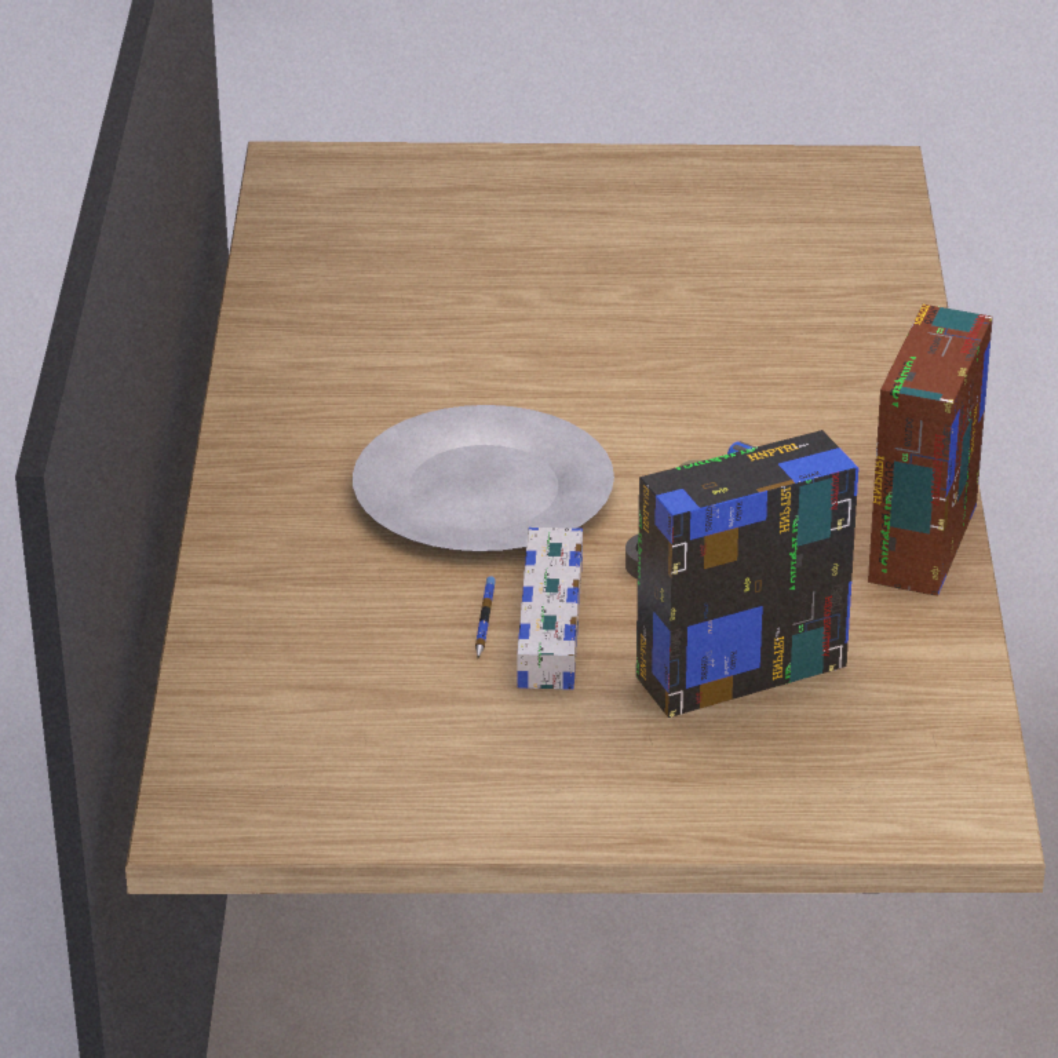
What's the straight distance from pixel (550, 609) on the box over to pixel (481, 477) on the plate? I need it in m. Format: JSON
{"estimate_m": 0.25}
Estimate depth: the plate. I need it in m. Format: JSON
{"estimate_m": 3.03}
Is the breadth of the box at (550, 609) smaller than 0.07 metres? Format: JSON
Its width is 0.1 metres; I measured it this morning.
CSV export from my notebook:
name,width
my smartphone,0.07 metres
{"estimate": false}
